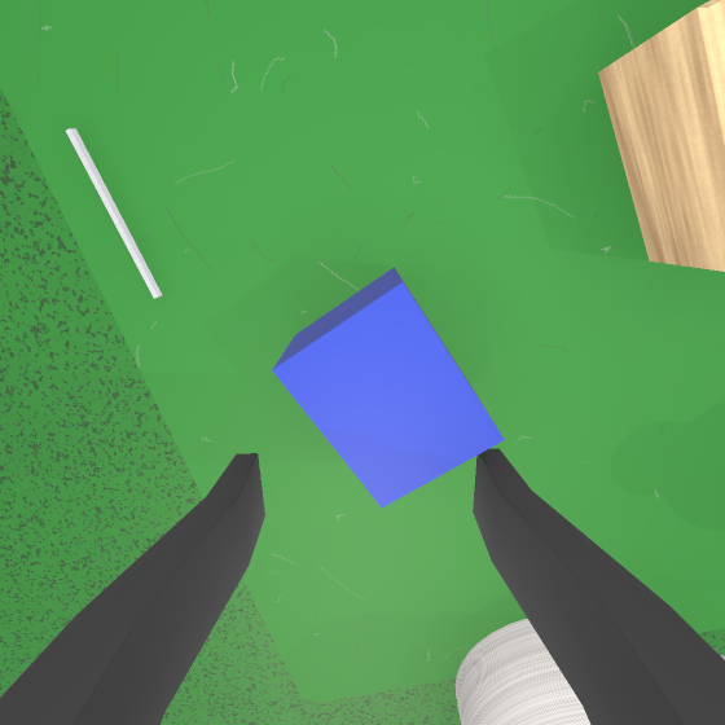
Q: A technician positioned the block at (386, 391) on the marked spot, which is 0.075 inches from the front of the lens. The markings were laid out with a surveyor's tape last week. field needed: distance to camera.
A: I think there's been a mix-up: it looks like 4.4 inches, not 0.075 inches.
